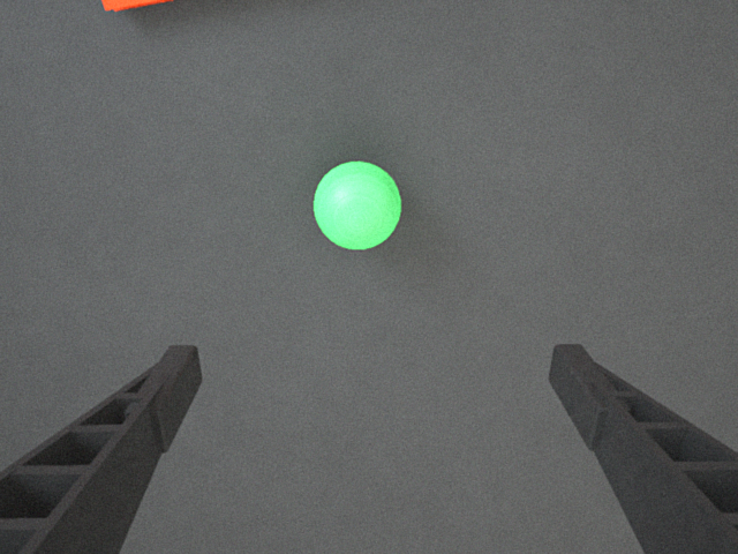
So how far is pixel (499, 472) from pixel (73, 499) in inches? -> 13.2 in
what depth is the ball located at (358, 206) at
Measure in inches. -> 8.8 in
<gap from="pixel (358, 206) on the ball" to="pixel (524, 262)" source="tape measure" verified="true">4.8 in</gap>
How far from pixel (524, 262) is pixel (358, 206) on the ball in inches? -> 4.8 in
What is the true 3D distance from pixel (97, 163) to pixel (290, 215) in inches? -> 4.2 in
